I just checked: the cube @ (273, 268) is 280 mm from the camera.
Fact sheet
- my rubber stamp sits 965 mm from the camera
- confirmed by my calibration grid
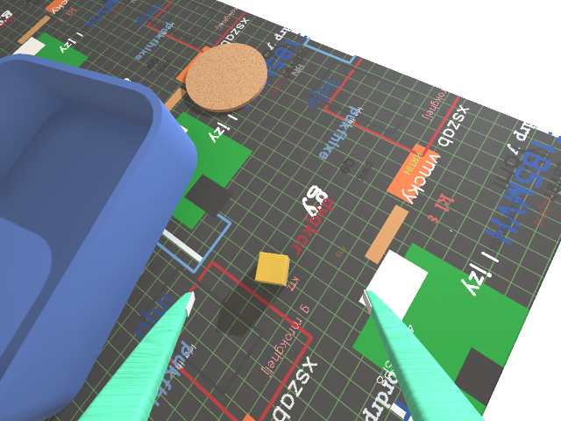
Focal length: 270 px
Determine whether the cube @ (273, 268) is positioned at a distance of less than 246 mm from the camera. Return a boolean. False
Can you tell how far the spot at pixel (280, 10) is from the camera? 1680 mm.
